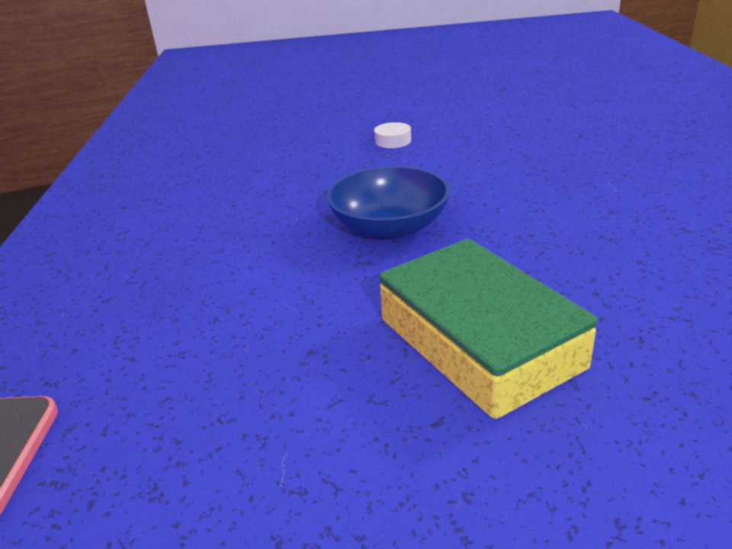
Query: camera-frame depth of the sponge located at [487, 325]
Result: The depth is 31.7 cm.
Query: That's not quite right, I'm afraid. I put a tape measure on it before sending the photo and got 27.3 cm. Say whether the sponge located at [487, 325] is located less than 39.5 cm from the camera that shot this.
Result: yes
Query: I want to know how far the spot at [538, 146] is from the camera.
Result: 50.6 cm.
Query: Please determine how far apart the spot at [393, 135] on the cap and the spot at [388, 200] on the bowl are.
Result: Straight line: 10.8 cm.
